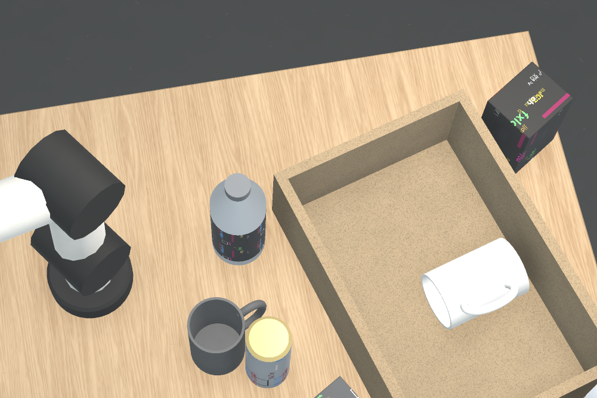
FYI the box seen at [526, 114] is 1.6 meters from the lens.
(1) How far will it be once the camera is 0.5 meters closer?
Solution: Going by the figure you gave, it's 1.1 meters.
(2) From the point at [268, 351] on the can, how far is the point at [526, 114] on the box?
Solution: 0.4 meters
